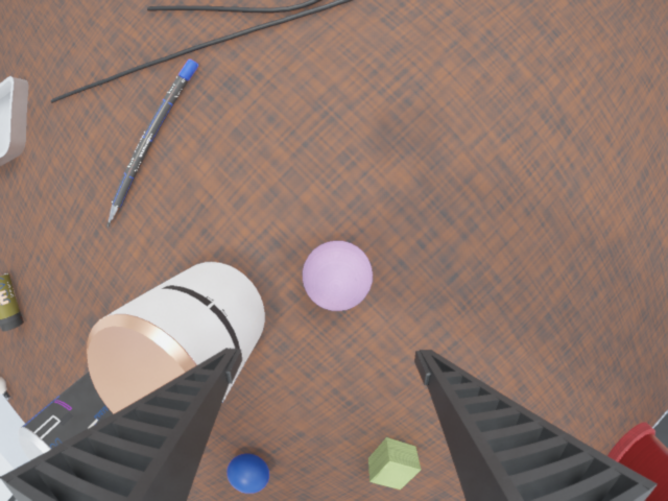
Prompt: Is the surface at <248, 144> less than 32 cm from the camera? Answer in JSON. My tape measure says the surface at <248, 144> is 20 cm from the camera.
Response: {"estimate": true}

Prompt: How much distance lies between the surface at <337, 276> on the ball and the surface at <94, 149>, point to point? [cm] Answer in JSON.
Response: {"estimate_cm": 22.3}

